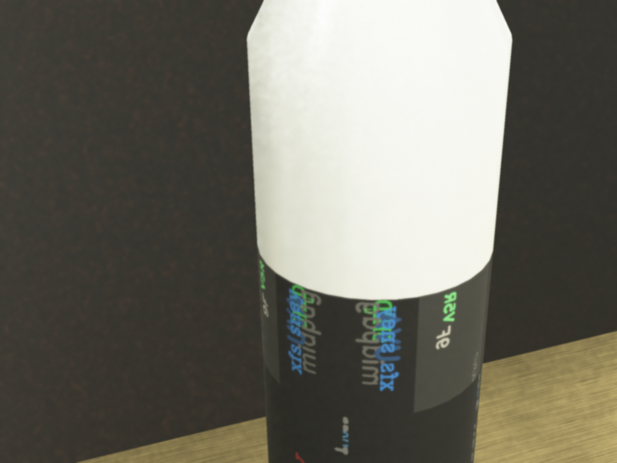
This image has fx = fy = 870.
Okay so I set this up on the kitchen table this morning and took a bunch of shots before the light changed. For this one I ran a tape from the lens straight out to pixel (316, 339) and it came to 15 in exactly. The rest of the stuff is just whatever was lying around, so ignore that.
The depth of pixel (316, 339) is 15 in.
